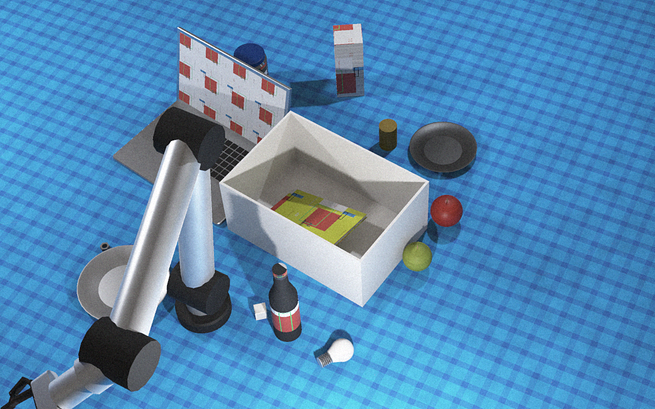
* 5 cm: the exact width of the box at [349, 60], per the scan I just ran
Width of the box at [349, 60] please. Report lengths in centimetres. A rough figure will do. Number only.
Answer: 5
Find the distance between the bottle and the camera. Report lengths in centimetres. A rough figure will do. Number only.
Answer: 167
